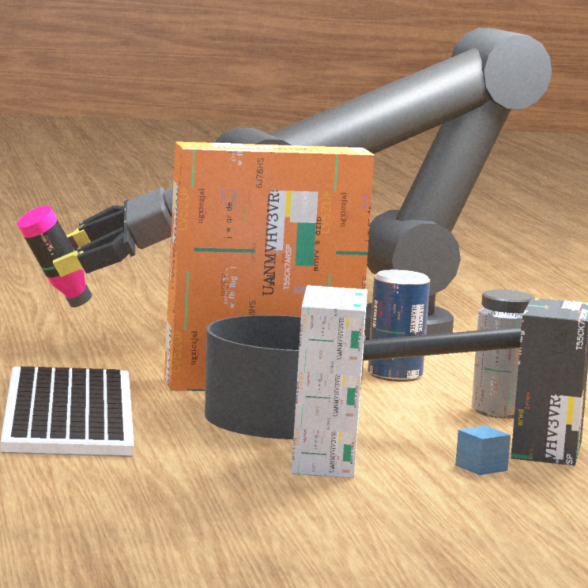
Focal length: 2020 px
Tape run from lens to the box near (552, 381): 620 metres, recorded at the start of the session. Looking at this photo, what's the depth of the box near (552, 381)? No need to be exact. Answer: That 620 metres doesn't fit this picture. I'd estimate 2 metres.
